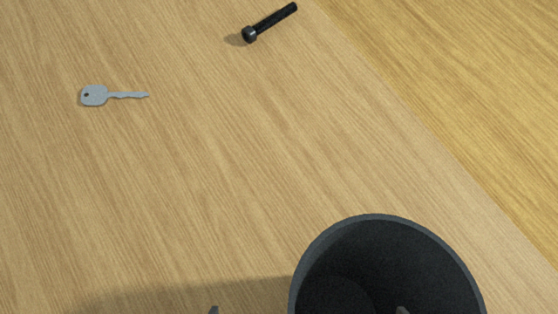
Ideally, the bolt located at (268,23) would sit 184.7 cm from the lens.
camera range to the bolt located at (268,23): 33.5 cm
